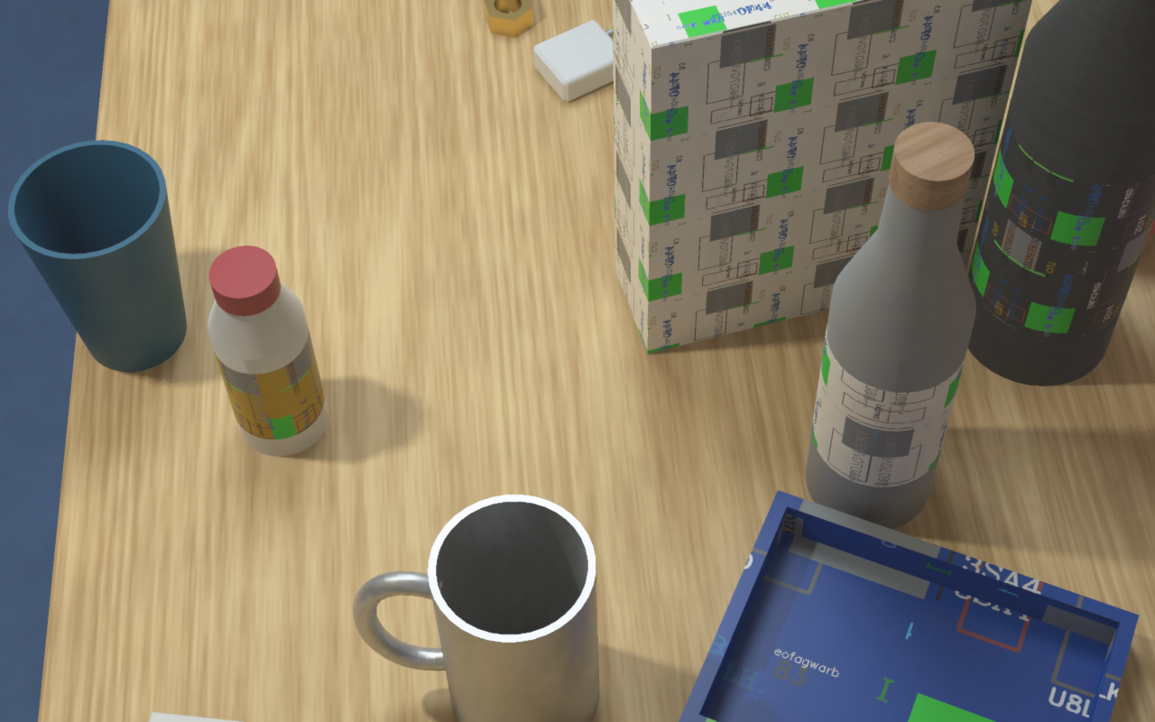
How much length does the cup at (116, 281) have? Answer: 11.7 cm
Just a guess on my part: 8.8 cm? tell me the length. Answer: 11.7 cm
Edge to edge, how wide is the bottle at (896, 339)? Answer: 5.8 cm
